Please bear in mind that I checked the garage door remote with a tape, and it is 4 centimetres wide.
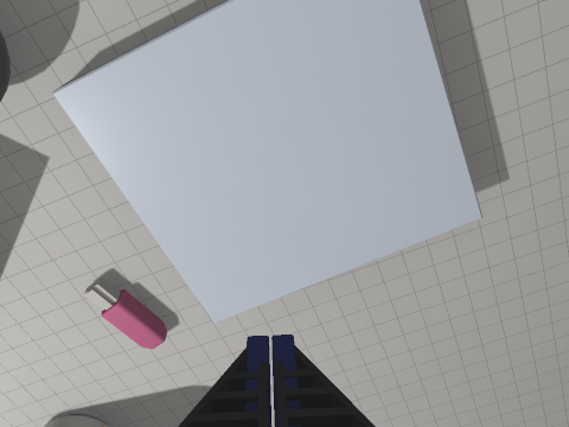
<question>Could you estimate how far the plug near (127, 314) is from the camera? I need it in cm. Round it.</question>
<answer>27 centimetres.</answer>
